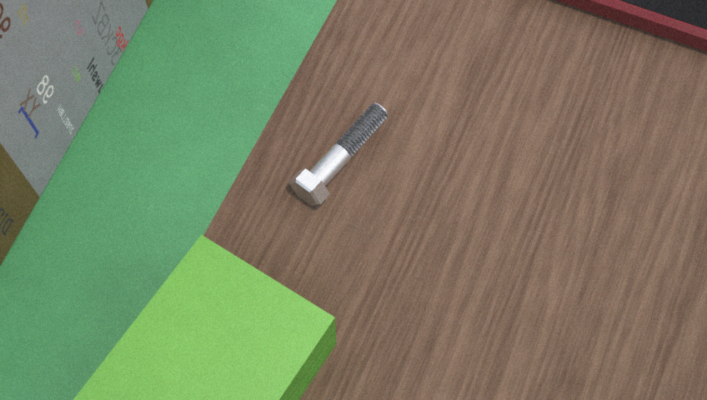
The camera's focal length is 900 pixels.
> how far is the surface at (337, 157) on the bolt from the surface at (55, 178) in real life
Approximately 7.7 centimeters.
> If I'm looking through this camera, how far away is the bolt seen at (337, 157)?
Approximately 23.7 centimeters.
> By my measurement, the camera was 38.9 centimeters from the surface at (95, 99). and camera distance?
38.9 centimeters.
